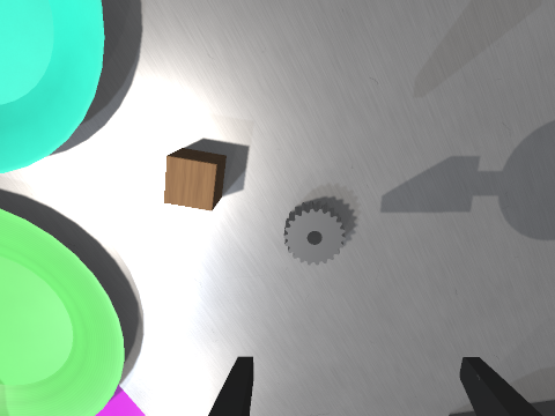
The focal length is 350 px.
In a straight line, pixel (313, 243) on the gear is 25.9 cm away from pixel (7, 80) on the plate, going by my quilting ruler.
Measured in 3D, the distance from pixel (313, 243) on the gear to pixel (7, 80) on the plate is 25.9 cm.
